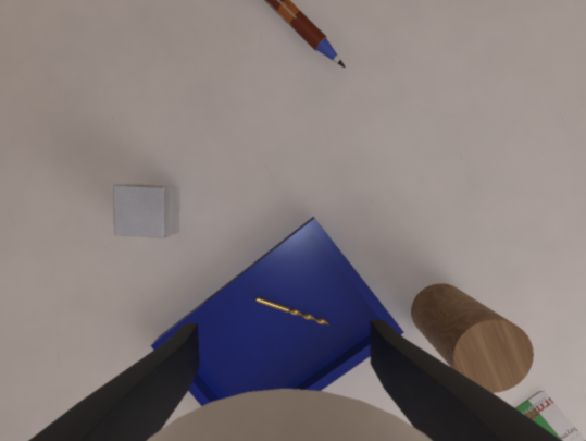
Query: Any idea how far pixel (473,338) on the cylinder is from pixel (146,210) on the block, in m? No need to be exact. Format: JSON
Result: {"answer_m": 0.19}
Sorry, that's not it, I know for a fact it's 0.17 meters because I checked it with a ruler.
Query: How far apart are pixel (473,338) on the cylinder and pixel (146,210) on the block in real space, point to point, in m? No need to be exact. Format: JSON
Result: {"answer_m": 0.17}
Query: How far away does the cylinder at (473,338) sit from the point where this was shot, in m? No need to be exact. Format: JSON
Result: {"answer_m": 0.16}
